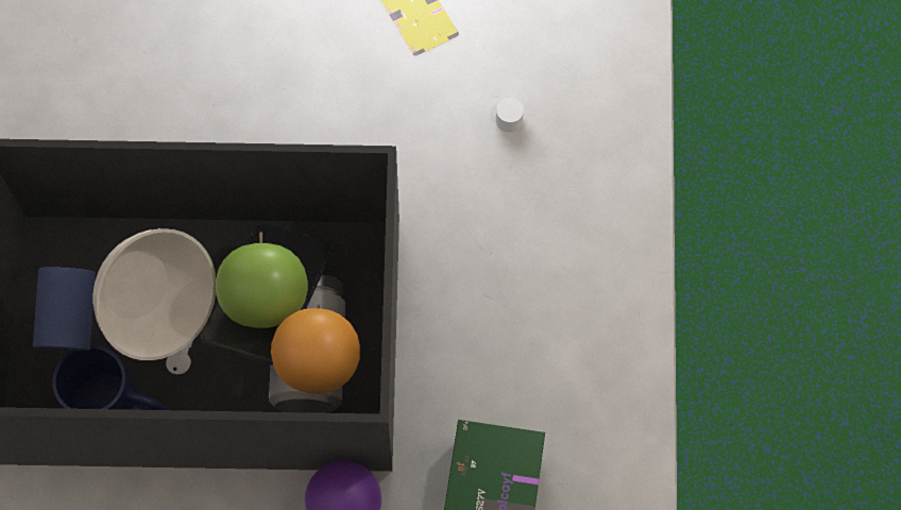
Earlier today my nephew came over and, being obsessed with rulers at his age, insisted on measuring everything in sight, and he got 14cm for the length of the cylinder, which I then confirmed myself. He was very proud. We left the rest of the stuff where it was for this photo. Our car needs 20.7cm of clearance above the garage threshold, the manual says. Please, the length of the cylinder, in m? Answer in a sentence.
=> The longest visible dimension of the cylinder is 0.14 m.
